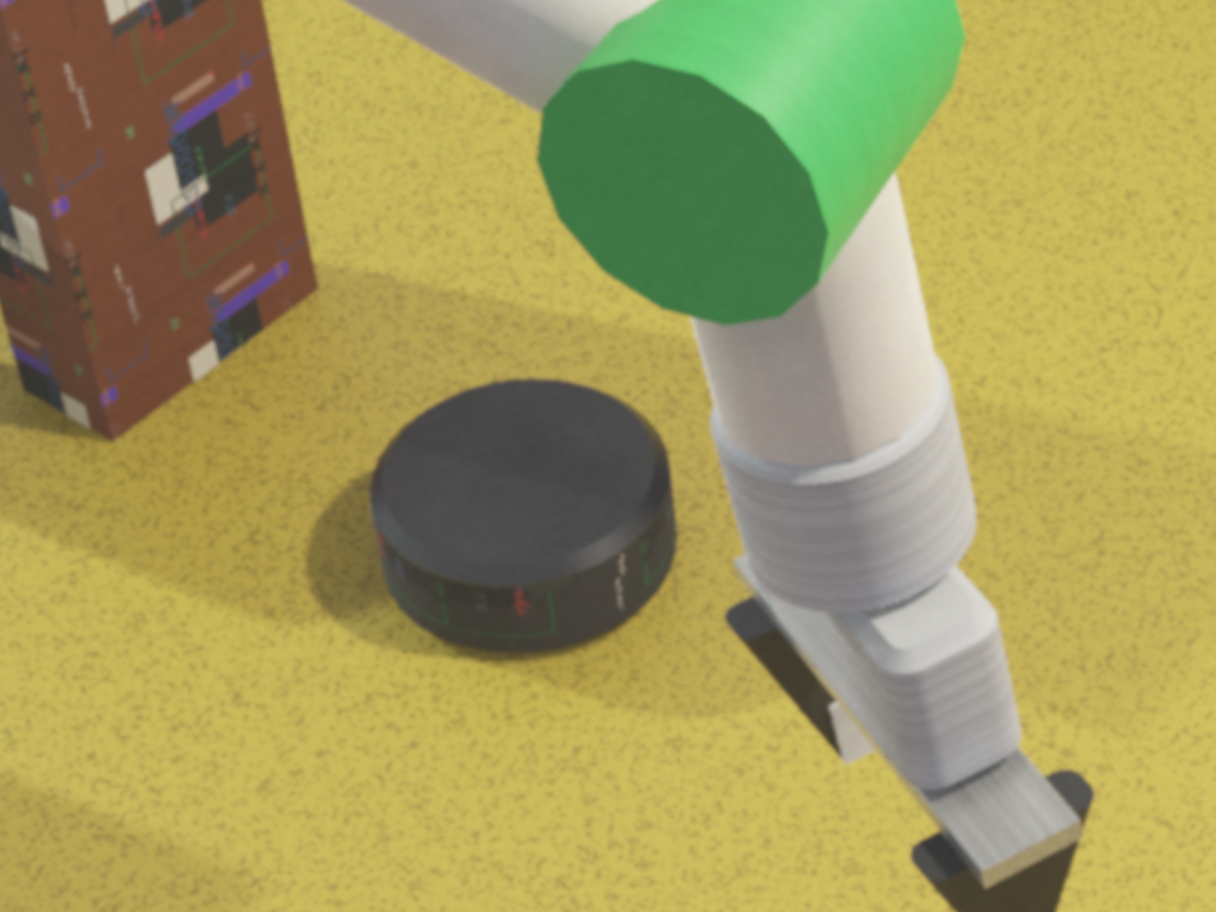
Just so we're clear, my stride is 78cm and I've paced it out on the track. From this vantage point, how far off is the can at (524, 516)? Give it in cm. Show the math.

Real size ≈ 8.3 cm
Edges: (377, 536), (672, 494)
Apparent size = √((672 − 377)² + (536 − 494)²) = 298 px
Focal length ≈ 3370 px
Distance = focal length × real size ÷ apparent size = 3370 × 8.3 ÷ 298 = 93.9 cm
